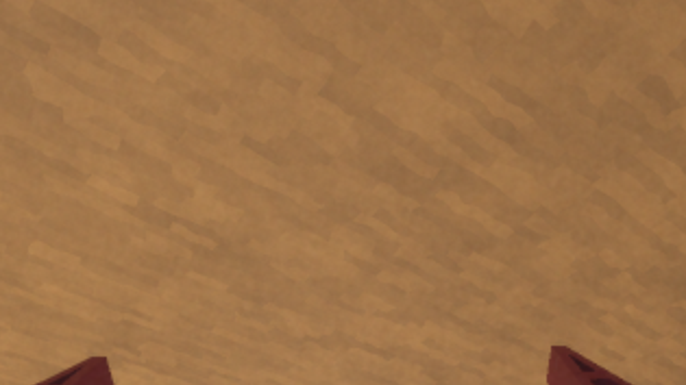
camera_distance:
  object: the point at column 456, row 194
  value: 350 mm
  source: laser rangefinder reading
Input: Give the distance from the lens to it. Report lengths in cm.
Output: 35 centimeters.
